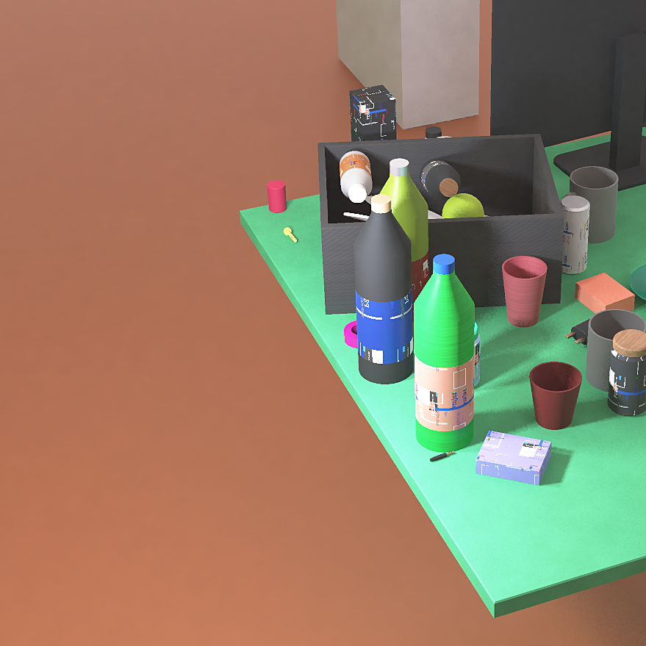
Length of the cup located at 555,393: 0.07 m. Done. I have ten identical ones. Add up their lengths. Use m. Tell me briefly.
It works out to 0.7 m.
